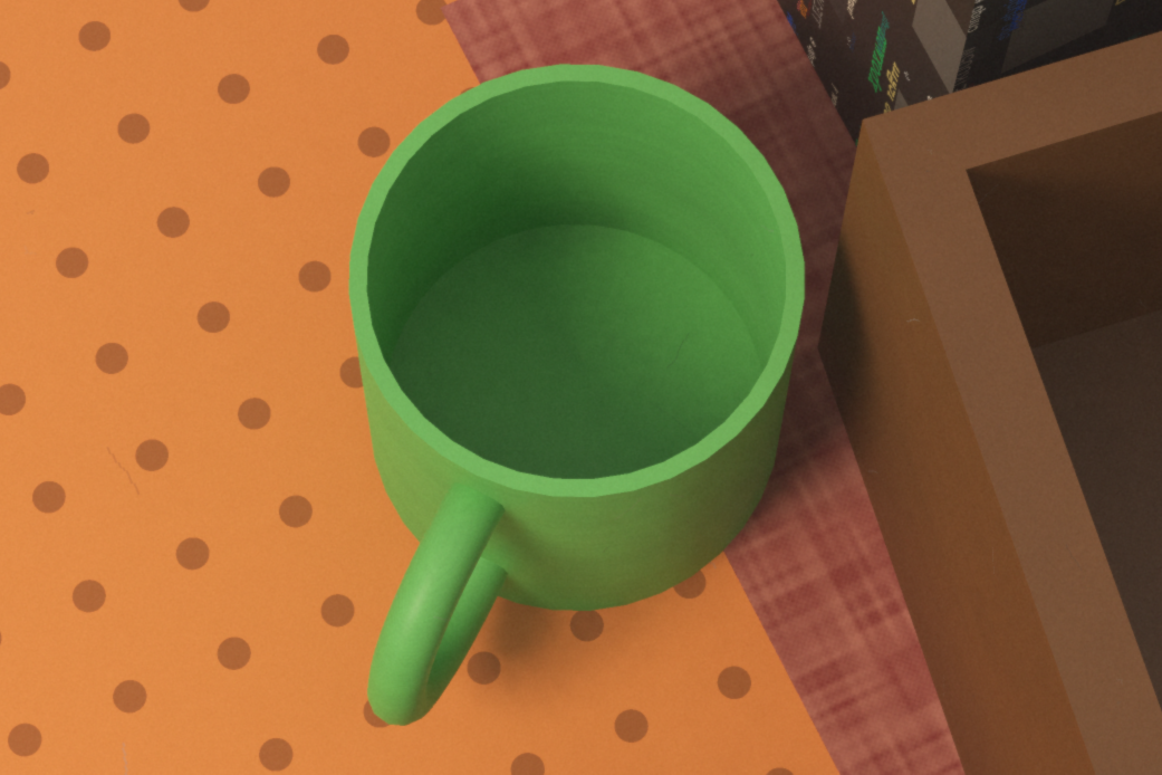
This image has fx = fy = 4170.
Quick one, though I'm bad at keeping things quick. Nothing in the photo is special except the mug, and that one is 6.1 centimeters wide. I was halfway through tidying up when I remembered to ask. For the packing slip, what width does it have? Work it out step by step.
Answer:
Actual size = 6.1 cm (your figure)
No estimate is needed, so the answer is 6.1 cm.
